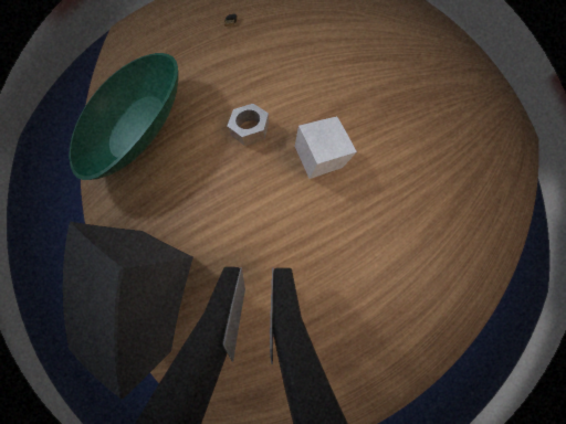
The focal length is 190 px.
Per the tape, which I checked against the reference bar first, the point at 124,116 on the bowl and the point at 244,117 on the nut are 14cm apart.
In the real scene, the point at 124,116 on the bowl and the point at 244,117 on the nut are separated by 14cm, point to point.
